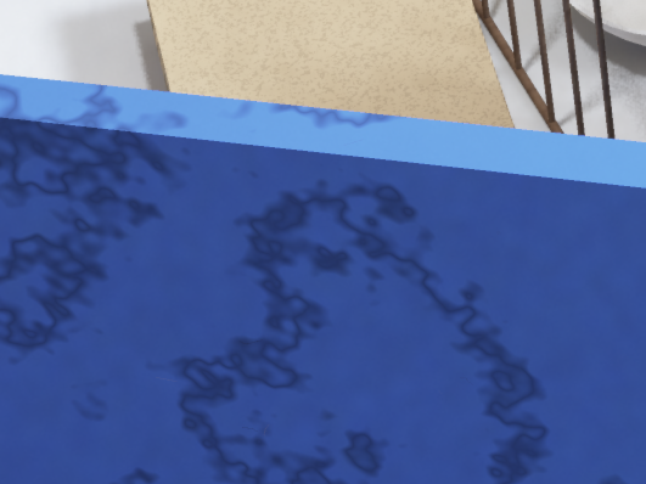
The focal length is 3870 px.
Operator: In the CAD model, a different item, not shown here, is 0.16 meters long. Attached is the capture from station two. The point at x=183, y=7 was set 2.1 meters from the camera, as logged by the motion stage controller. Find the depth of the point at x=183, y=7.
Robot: 2.1 meters
